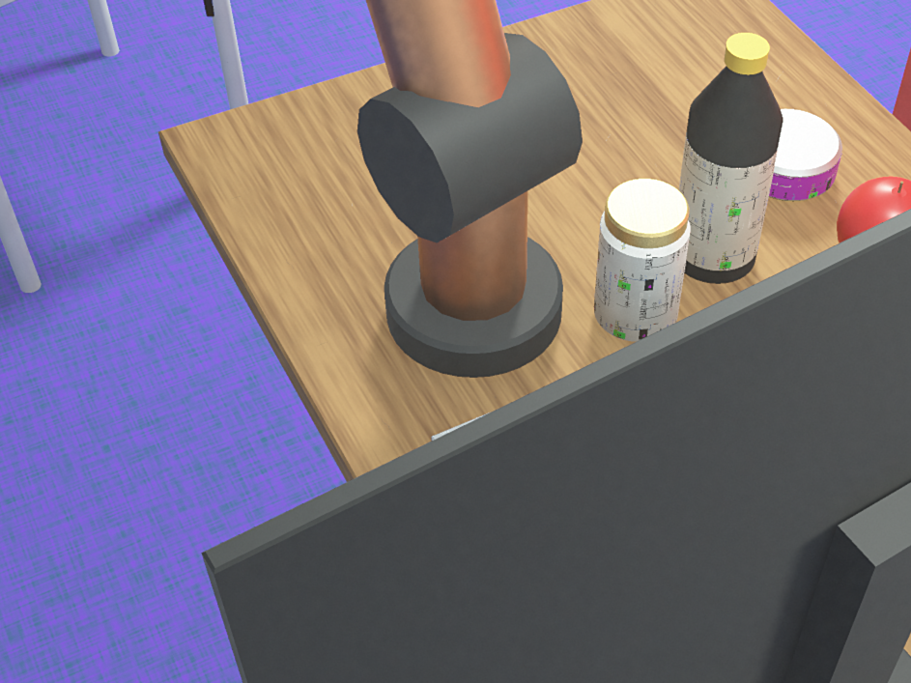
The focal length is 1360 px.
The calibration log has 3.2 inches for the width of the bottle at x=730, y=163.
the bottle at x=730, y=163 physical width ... 3.2 inches.
